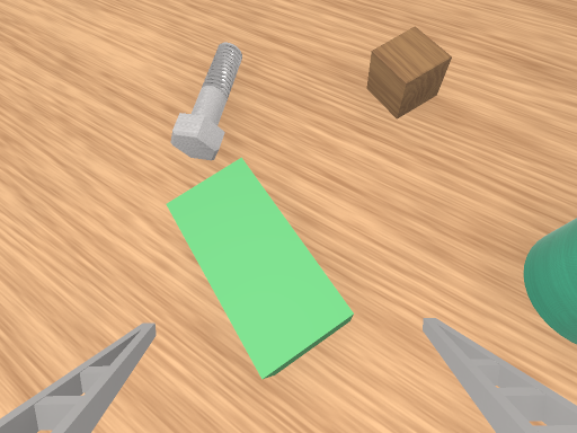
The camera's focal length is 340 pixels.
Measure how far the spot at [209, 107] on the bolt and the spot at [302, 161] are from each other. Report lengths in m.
The distance is about 0.073 m.
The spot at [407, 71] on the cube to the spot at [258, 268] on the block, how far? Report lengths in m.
Close to 0.149 m.
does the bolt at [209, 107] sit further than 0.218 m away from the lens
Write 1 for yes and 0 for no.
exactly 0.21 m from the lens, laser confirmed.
0
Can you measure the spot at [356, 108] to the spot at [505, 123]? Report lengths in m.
Straight line: 0.09 m.
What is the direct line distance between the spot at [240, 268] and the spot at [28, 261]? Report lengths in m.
It comes to 0.15 m.
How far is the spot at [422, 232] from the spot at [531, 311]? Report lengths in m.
Straight line: 0.062 m.
